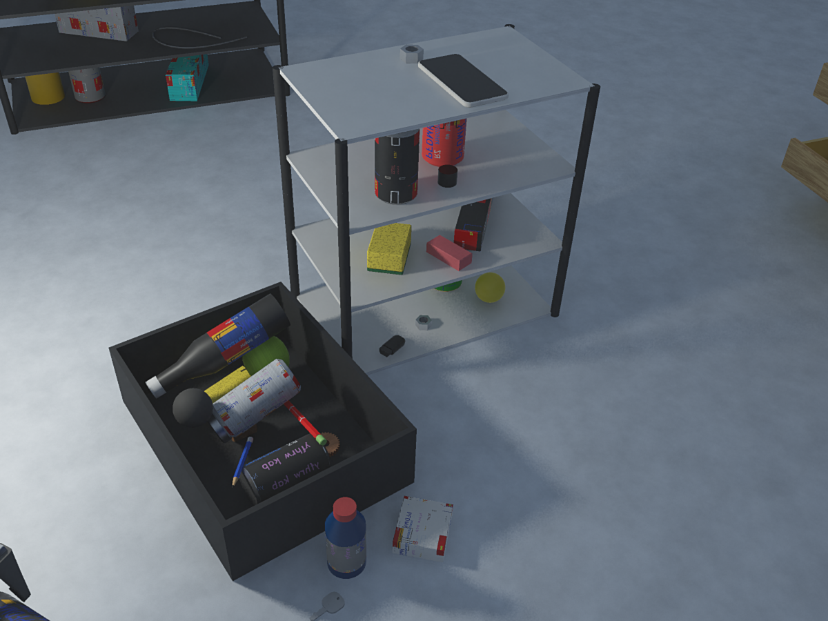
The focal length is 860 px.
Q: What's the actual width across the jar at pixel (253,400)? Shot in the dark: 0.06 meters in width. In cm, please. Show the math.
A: Depth ≈ 128.6 cm
Edges: (240, 384), (263, 417)
Size in pixels = √((263 - 240)² + (417 - 384)²) = 40 px
Real size = depth · size in pixels / focal length = 128.6 · 40 / 860 = 6.0 cm
